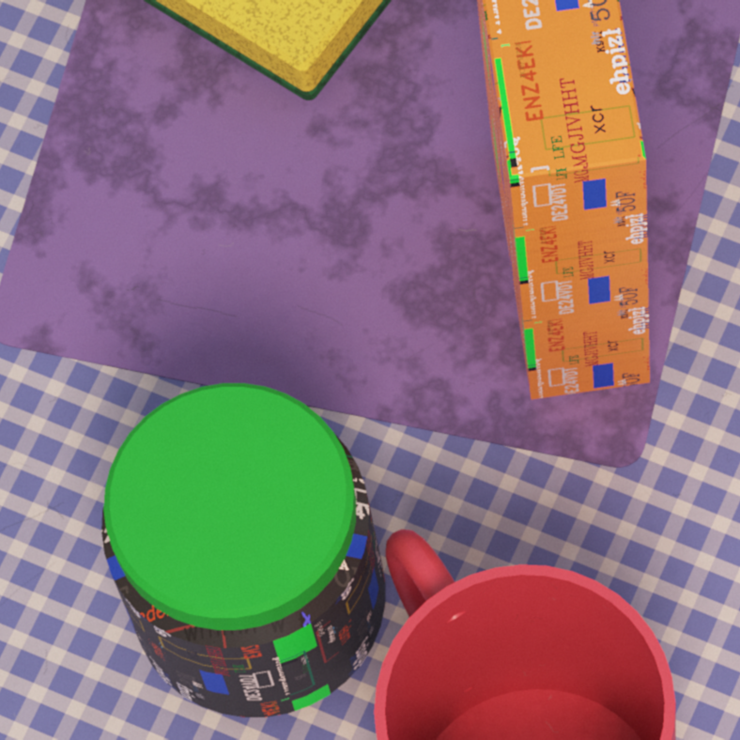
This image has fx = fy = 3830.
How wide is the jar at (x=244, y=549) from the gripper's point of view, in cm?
In reality, the jar at (x=244, y=549) is 7.8 centimetres wide.
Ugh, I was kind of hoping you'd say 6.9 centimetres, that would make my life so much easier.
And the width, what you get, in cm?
For the jar at (x=244, y=549), the width is 7.8 centimetres.
